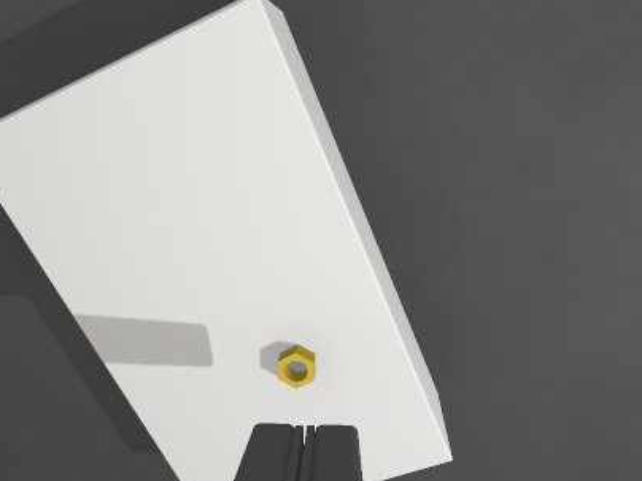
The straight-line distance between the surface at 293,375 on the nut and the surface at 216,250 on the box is 4 cm.
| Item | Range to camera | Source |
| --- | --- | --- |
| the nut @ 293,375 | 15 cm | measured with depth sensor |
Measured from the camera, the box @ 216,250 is 14.3 cm away.
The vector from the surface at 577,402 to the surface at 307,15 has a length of 17.1 cm.
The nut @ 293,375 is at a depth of 15 cm.
